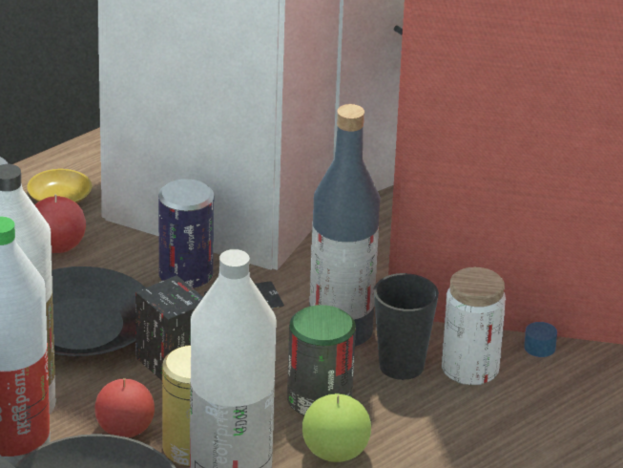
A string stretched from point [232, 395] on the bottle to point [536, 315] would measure 52 cm.
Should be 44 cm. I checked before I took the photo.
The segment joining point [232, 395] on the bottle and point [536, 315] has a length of 44 cm.
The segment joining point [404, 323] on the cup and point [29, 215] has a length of 39 cm.
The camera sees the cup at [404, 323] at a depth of 242 cm.
